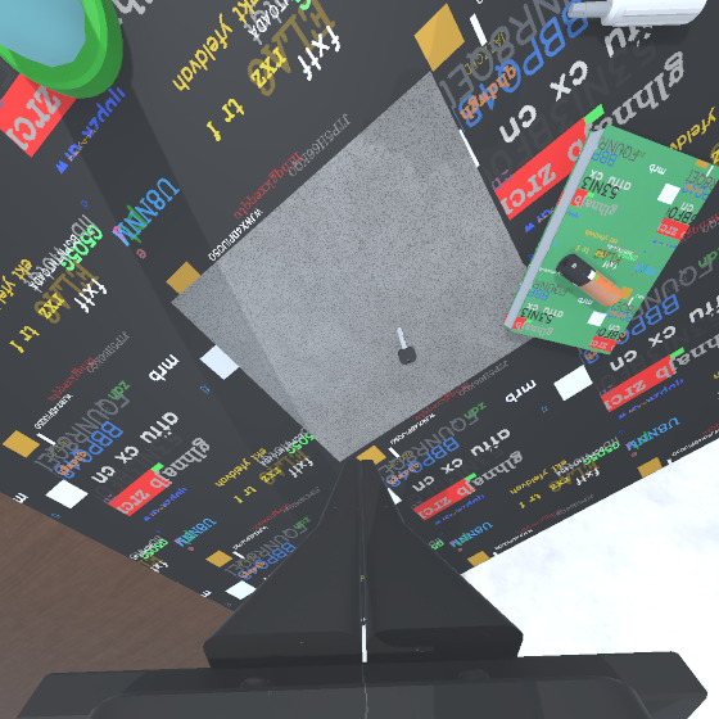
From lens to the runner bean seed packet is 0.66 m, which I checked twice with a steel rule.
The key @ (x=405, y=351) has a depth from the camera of 0.36 m.
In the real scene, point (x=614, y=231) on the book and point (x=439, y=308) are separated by 0.18 m, point to point.
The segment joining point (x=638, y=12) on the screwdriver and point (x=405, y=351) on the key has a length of 0.34 m.
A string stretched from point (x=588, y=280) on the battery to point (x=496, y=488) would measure 0.33 m.
